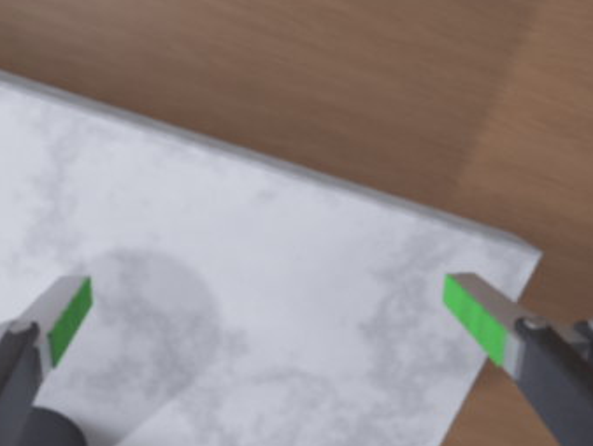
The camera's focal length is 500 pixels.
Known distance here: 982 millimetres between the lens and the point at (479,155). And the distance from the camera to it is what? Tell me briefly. Relative to the camera, the point at (479,155) sits at a depth of 982 millimetres.
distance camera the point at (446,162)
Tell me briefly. Measured from the camera, the point at (446,162) is 978 millimetres away.
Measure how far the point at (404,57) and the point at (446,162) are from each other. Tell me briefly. Measured point to point, the point at (404,57) and the point at (446,162) are 215 millimetres apart.
